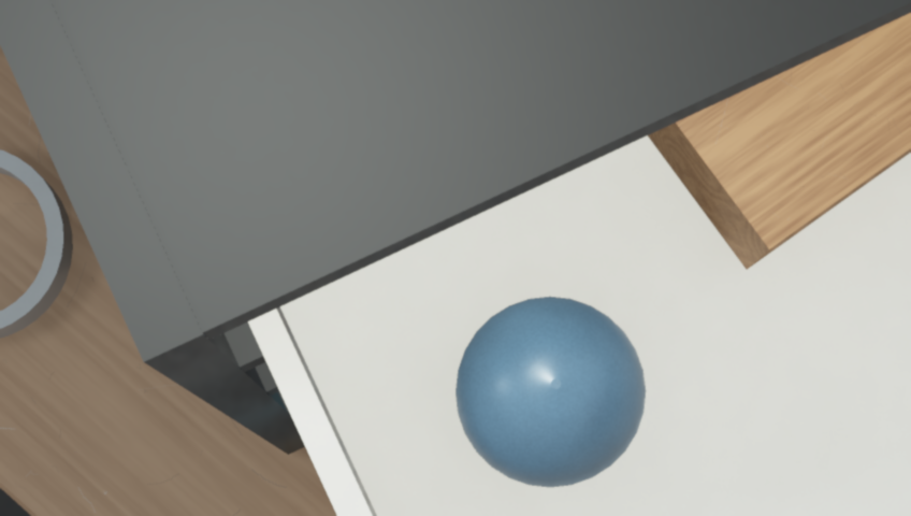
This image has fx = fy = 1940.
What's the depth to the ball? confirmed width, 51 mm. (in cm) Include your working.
Physical span ~ 5.1 cm (from the question)
Edges: (483, 459), (617, 325)
Span in the image = sqrt((617 - 483)**2 + (459 - 325)**2) = 190 px
Distance = focal length * physical span / span in the image = 1940 * 5.1 / 190 = 52.1 cm
